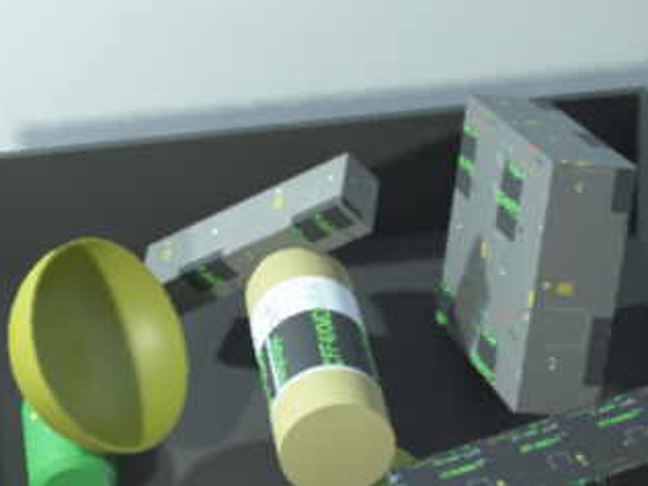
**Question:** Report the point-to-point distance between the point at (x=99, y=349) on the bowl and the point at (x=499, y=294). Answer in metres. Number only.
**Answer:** 0.28

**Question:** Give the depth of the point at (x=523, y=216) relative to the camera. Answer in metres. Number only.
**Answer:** 1.62

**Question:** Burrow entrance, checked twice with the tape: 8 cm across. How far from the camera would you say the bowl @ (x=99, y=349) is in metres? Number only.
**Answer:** 1.69

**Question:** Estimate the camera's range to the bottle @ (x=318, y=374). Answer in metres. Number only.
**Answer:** 1.57

